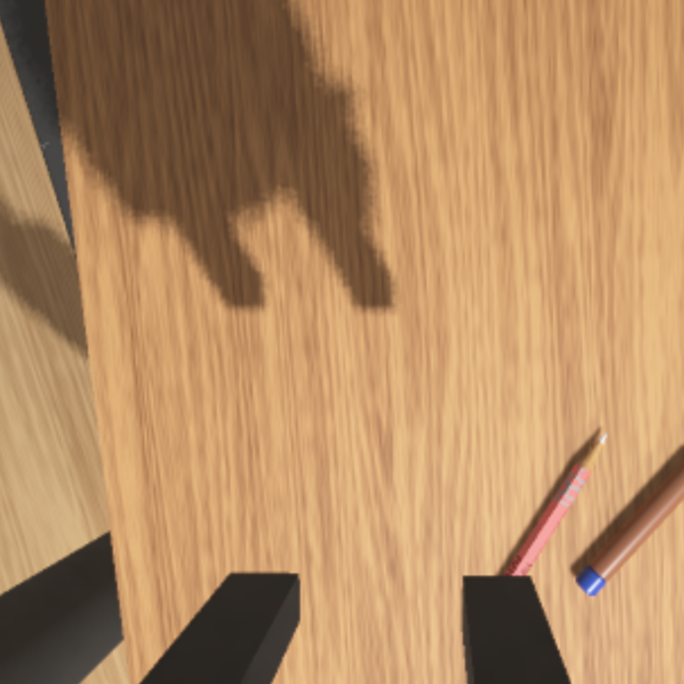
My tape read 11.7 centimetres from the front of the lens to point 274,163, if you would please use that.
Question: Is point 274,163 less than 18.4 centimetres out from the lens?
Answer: Yes

